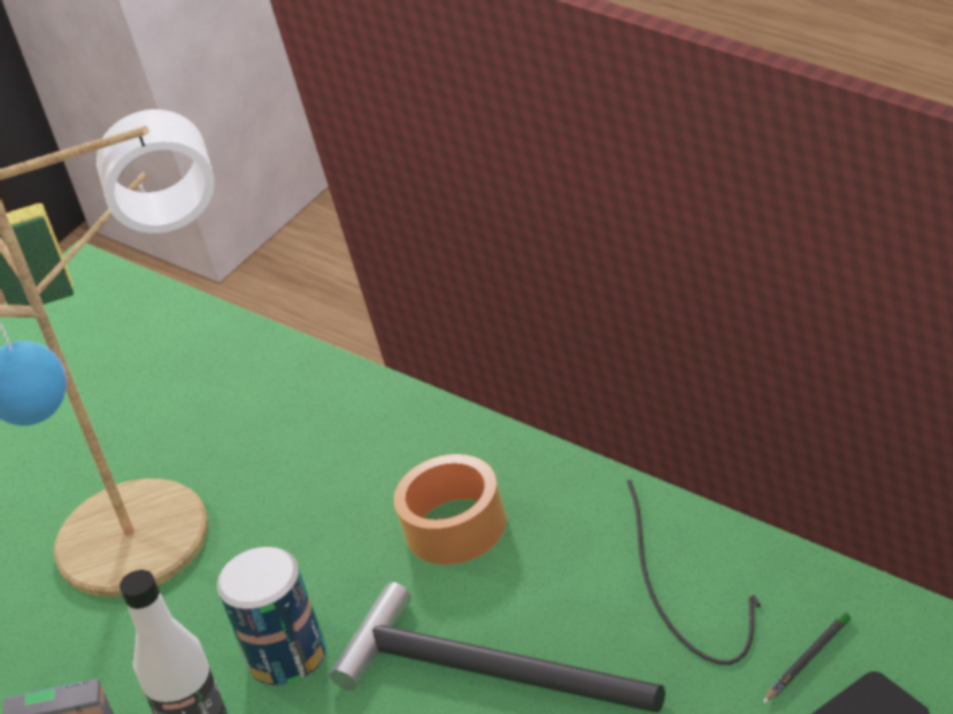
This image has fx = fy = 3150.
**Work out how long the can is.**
Roughly 0.4 feet.

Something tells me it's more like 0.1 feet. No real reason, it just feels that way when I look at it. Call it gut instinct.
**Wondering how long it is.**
Roughly 0.4 feet.

